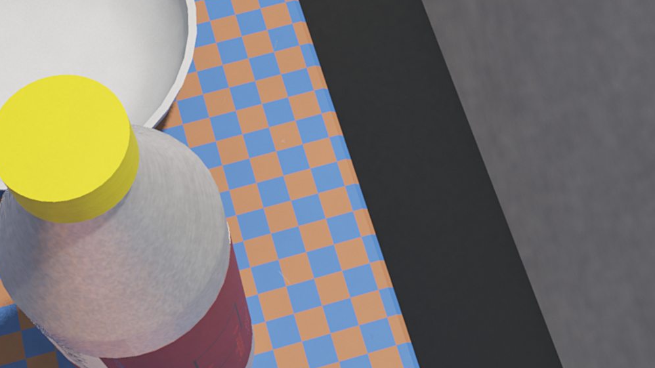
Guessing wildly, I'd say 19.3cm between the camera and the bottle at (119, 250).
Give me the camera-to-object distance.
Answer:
about 24.8cm
